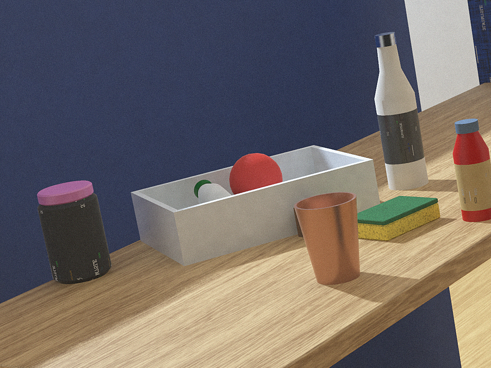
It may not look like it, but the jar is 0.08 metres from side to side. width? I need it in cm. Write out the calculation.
True size ≈ 8.0 cm (your figure)
Answer: 8.0 cm
